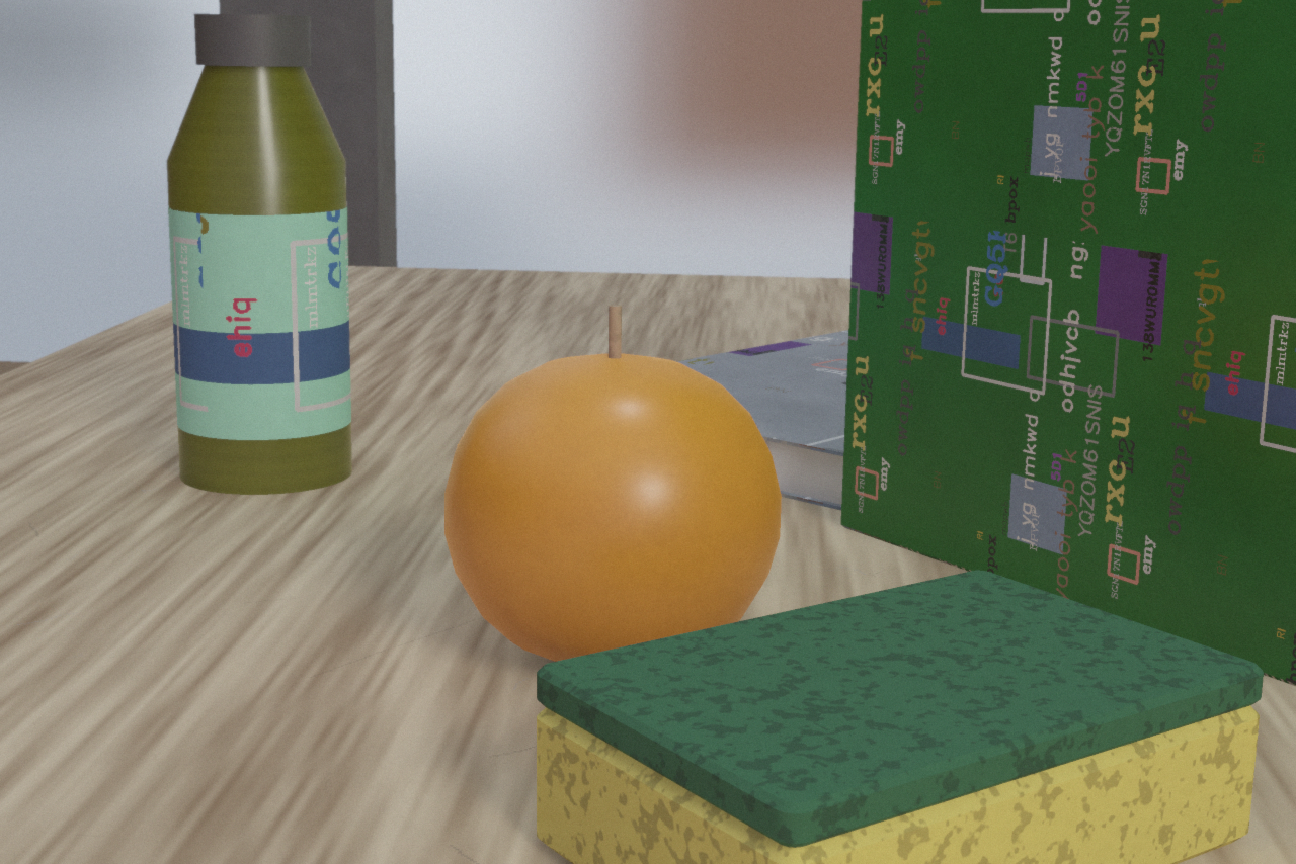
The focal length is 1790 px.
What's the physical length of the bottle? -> 12.6cm
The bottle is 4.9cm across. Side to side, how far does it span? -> 4.9cm
